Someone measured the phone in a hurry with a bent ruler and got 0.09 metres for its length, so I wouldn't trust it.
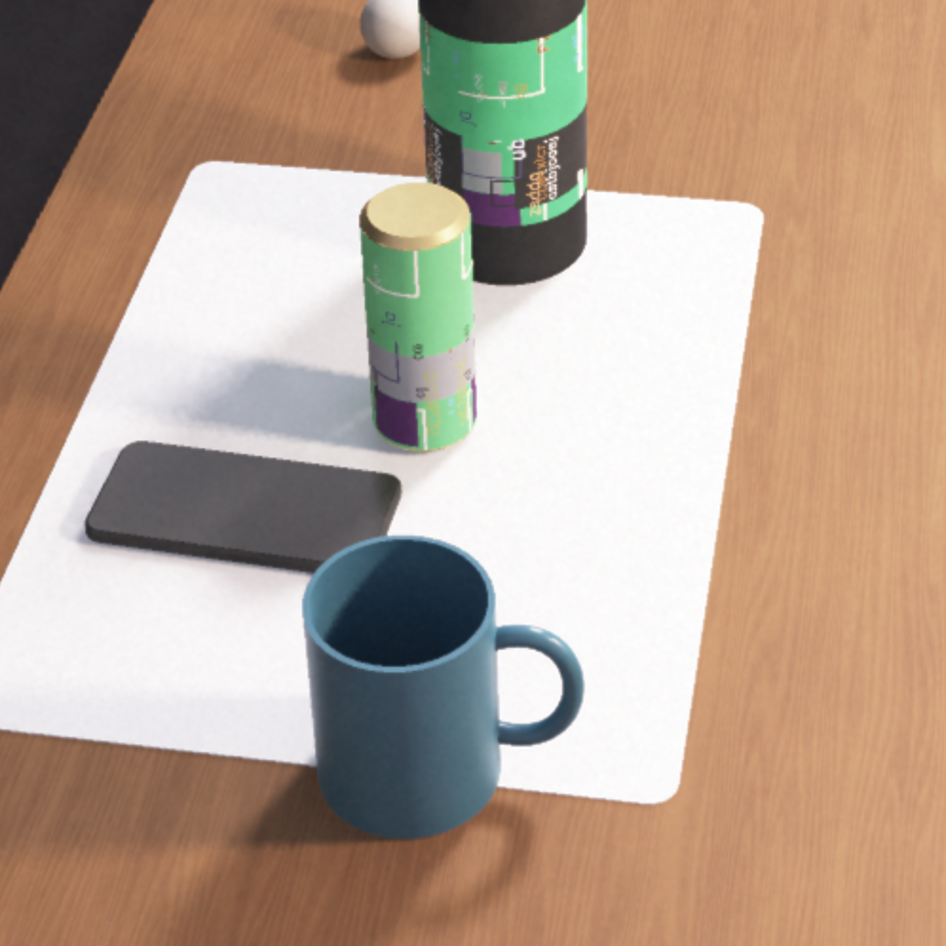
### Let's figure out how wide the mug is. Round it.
Roughly 0.12 metres.

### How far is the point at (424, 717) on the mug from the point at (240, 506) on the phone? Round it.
Around 0.23 metres.

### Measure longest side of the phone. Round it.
0.14 metres.

